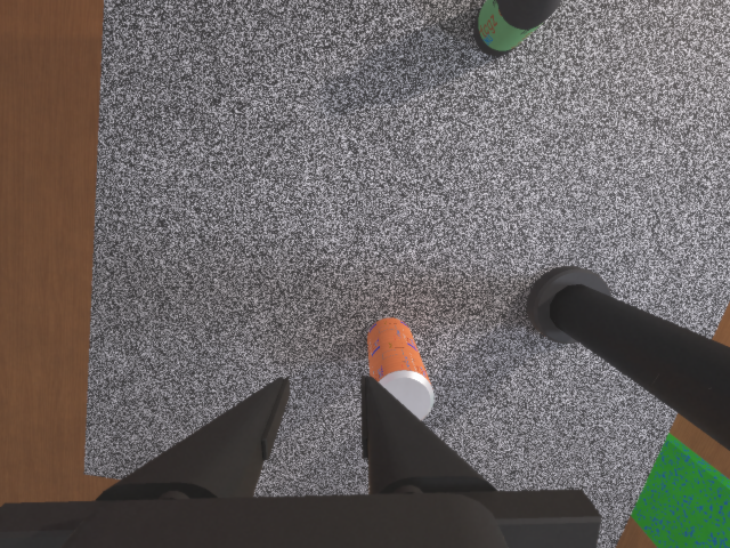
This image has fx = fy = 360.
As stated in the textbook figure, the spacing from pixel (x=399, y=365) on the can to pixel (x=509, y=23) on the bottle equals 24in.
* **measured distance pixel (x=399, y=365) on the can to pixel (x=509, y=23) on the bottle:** 24in
